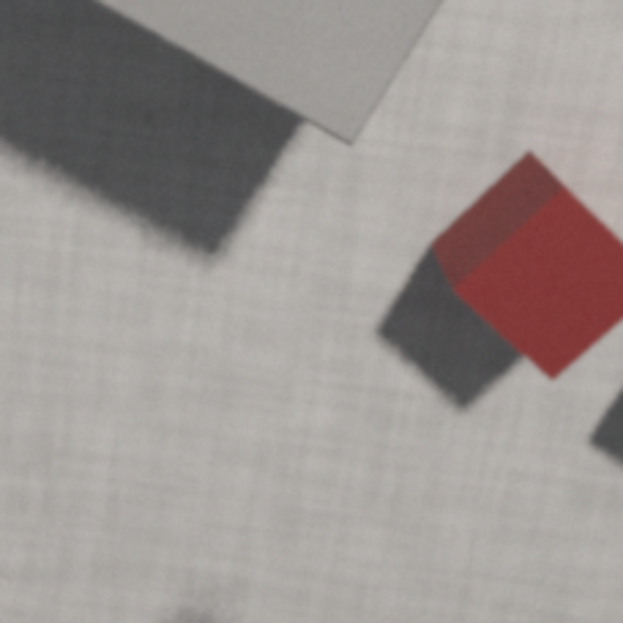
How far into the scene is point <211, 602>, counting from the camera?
0.274 m
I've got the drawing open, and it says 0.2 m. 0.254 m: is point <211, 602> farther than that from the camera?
no
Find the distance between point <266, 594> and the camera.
0.2 m
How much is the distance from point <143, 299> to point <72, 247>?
0.014 m
